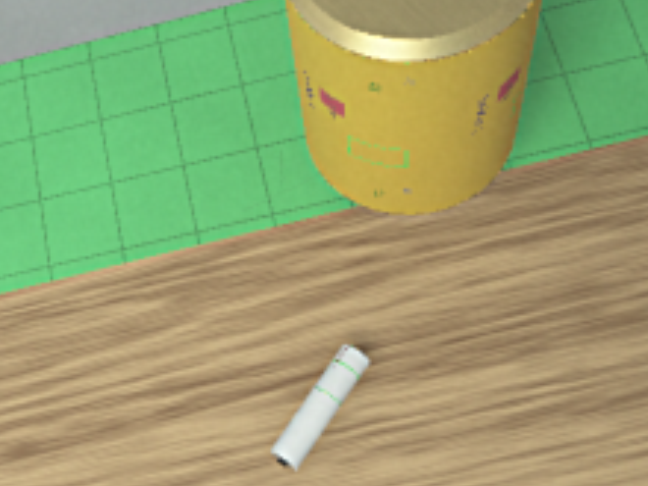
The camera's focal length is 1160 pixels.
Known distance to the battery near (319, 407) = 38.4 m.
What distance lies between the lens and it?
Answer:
38.4 m can't be right. It looks like about 38.4 centimetres.
